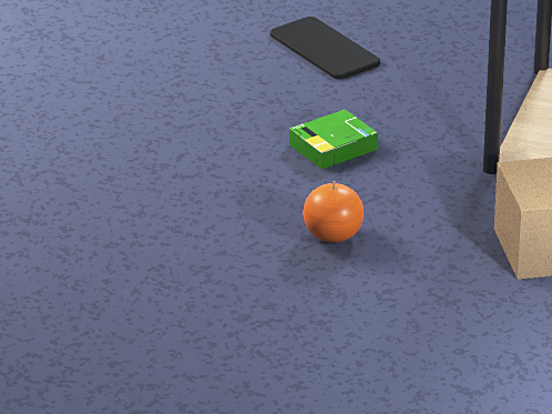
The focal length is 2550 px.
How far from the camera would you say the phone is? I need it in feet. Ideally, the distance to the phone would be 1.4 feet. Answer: The depth is 11.3 feet.
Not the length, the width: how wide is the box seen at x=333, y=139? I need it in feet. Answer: 0.3 feet wide.
